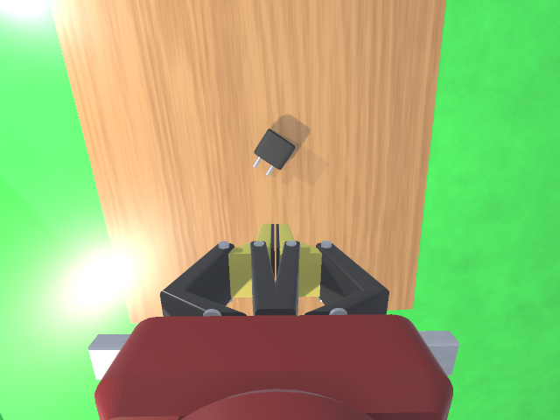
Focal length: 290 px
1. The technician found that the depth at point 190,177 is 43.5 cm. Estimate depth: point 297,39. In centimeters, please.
38
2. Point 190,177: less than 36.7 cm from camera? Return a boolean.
False
